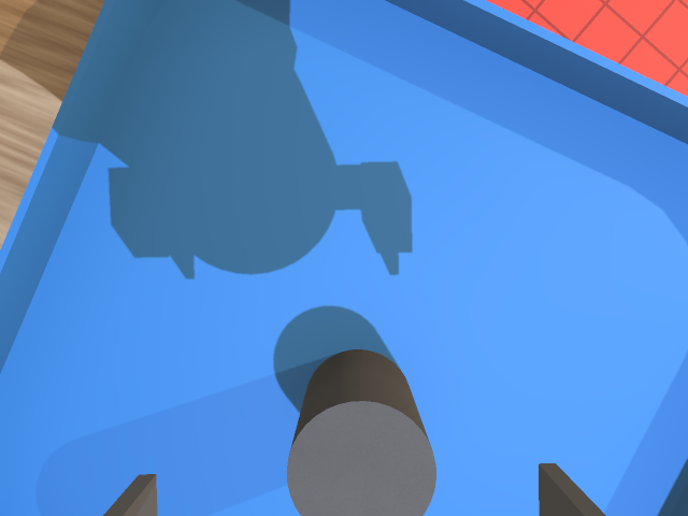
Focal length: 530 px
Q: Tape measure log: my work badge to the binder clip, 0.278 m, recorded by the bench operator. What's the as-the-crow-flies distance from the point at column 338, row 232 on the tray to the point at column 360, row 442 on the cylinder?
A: Estimated: 0.094 m.
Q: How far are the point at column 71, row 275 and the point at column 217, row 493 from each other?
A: Straight line: 0.117 m.
